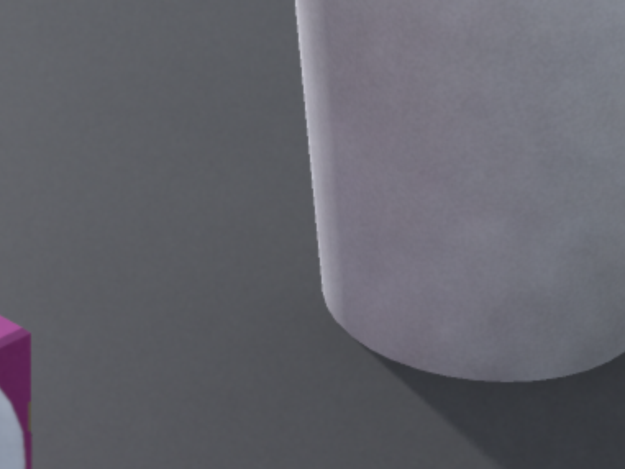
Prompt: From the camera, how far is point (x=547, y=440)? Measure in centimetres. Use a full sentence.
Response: Seen from the camera, point (x=547, y=440) lies at a depth of 45.8 cm.

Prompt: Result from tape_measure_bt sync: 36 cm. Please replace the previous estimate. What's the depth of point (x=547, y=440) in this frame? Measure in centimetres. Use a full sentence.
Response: Relative to the camera, point (x=547, y=440) sits at a depth of 36 cm.

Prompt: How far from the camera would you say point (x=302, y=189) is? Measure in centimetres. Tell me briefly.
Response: In camera coordinates, point (x=302, y=189) has a depth of 42.1 cm.

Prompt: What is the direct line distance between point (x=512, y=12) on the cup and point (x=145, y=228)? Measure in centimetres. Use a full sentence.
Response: As the crow flies, point (x=512, y=12) on the cup to point (x=145, y=228) is 9.2 cm.

